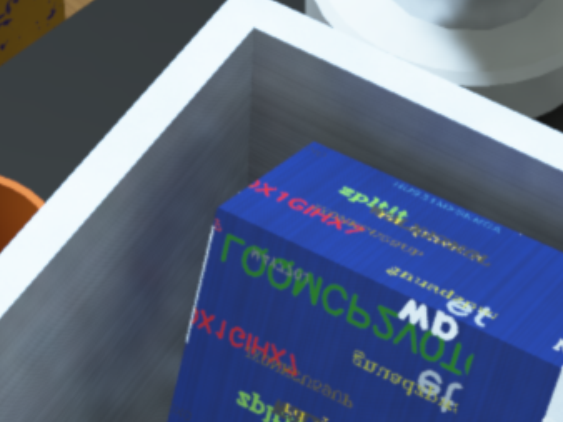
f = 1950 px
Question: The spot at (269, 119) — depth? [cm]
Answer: Approximately 65.8 cm.

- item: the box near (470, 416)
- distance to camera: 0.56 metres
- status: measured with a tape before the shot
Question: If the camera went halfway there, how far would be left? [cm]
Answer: It works out to 28 cm.

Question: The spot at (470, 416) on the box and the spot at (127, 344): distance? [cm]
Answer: I get 14.3 cm.

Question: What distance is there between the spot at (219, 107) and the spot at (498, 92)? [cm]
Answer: I get 21 cm.

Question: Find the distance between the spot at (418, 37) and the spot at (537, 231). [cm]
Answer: I get 21.2 cm.

